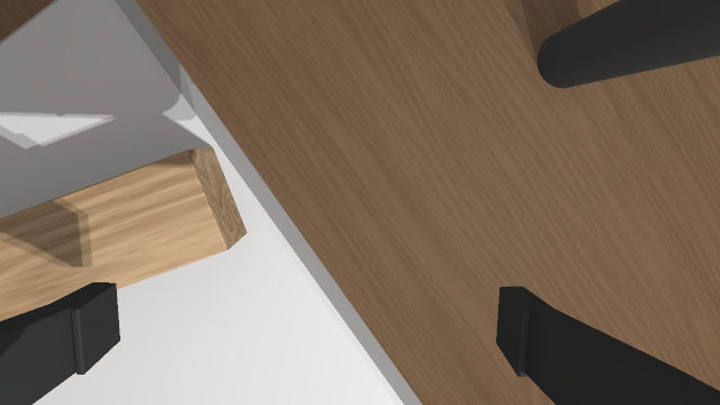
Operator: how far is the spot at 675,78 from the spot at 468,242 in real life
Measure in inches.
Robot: 16.7
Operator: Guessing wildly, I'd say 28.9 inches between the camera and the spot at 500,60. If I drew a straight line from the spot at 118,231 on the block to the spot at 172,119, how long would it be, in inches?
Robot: 1.8
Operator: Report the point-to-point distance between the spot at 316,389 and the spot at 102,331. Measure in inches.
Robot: 3.6
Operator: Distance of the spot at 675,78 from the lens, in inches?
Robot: 30
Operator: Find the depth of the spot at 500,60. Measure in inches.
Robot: 29.9
